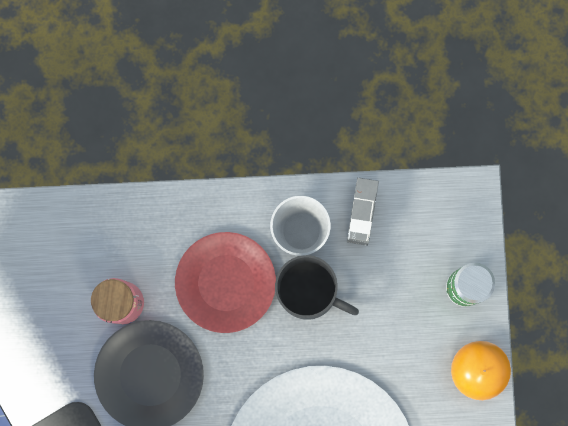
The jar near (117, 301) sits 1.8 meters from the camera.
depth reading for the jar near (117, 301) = 1.8 meters
